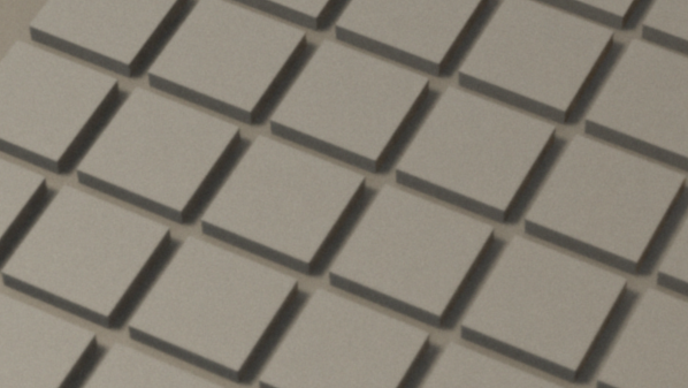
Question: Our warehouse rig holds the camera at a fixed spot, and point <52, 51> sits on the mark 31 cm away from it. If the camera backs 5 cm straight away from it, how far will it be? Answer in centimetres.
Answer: 36 cm

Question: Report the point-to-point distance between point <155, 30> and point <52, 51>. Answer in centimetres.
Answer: 1.2 cm

